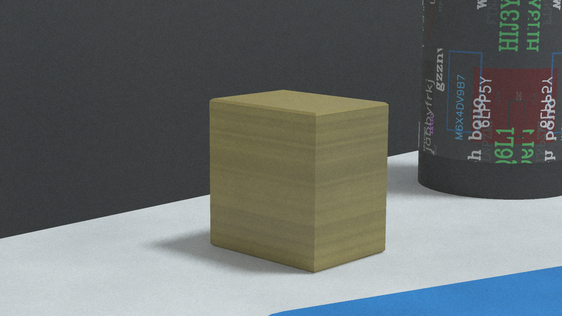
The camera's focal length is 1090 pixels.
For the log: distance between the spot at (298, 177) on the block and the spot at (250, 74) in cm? About 36.8cm
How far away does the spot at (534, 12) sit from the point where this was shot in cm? About 42.9cm
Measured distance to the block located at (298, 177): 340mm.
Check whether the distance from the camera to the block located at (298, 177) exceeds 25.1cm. Yes
